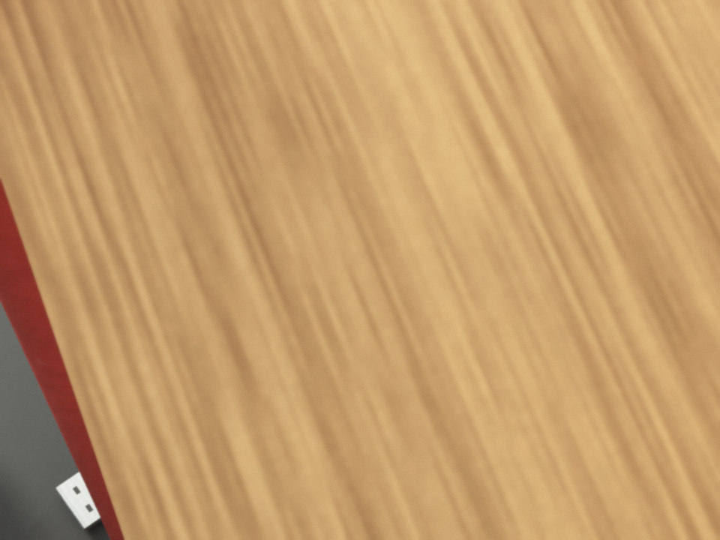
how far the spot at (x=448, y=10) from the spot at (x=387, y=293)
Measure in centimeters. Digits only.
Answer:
4
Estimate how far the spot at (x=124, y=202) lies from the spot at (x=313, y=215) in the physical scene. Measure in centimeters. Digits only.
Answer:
2
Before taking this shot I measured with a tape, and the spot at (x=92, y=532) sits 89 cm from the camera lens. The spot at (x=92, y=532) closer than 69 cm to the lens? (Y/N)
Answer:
N.
